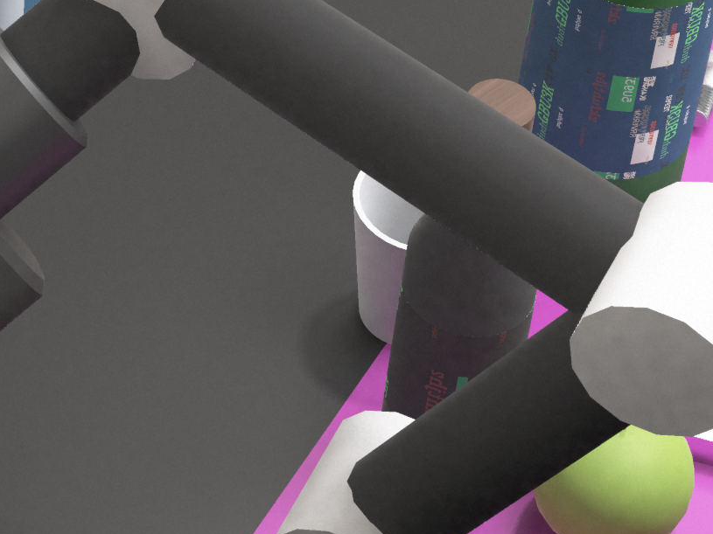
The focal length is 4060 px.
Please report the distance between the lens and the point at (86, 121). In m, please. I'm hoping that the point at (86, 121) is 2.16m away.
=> ~2.01m
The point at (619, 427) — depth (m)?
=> ~1.5m
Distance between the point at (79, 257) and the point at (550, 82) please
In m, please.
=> ~0.24m
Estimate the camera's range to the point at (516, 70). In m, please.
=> ~2.06m
